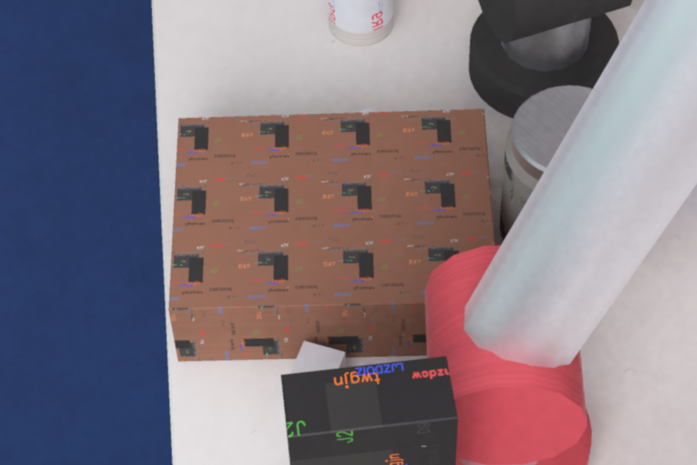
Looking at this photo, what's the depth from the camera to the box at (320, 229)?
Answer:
1165 mm
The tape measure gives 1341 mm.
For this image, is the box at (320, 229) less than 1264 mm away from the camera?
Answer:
No
